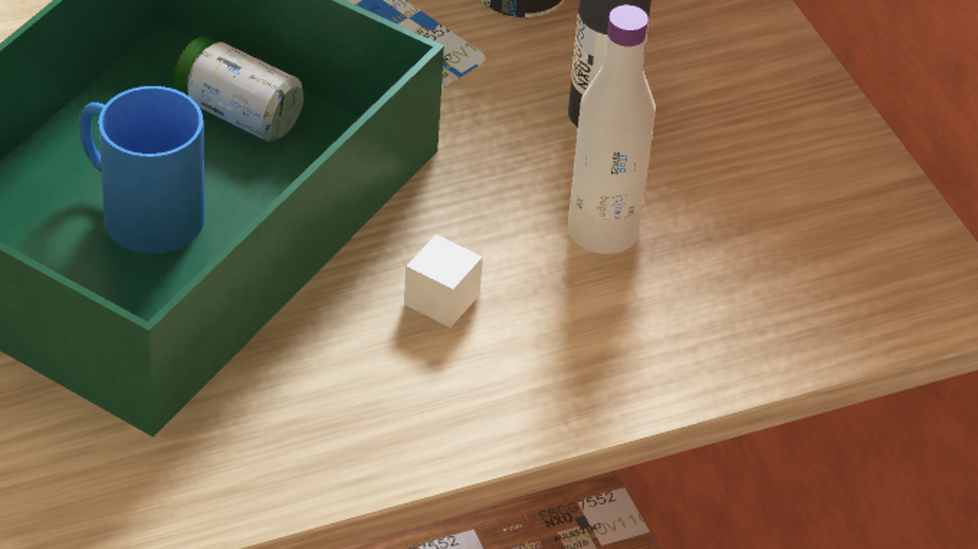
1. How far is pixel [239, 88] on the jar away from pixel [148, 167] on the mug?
0.17m.
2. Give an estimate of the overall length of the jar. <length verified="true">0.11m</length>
0.11m.
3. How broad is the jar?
0.06m.
